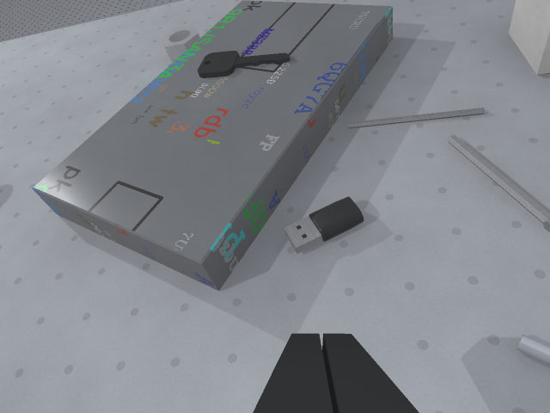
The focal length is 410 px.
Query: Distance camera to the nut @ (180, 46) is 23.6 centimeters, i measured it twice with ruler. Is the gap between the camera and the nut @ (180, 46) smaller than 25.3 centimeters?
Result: Yes
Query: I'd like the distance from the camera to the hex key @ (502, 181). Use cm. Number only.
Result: 13.6
